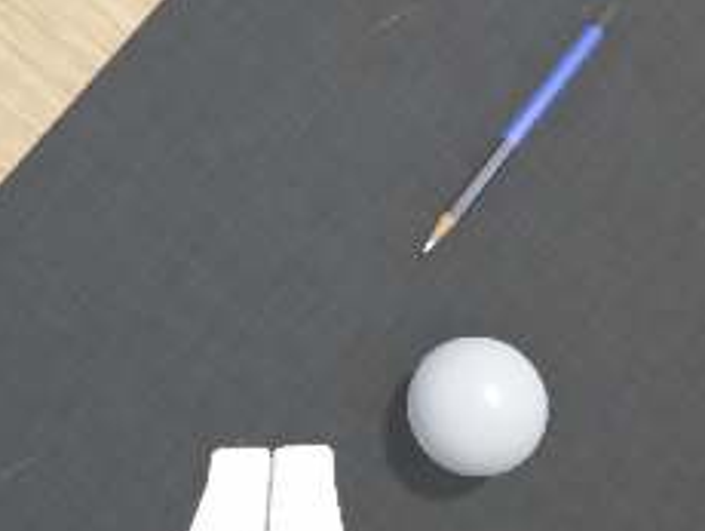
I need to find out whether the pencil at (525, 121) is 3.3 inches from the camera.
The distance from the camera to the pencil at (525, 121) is 12 inches.
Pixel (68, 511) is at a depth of 10.9 inches.
